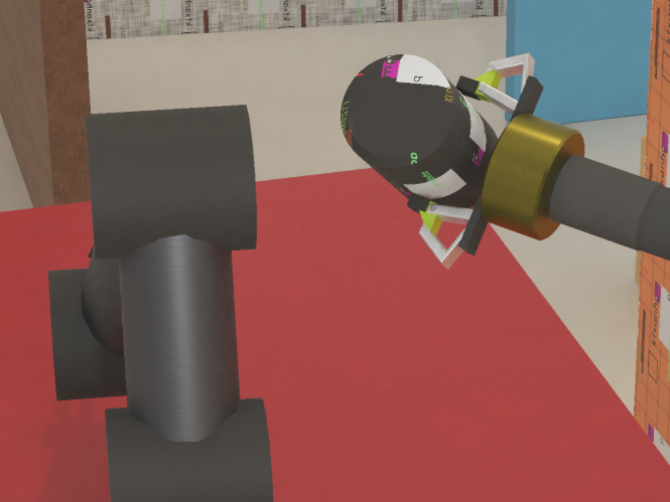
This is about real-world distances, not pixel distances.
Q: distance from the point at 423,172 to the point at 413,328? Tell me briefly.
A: My estimate is 1.9 feet.
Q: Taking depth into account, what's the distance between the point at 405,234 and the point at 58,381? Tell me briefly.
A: They're about 2.1 feet apart.
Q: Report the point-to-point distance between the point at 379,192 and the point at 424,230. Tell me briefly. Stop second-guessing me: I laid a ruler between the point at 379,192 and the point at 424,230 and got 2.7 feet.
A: You said it's 2.7 feet.
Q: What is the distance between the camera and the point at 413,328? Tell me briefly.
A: 7.2 feet.
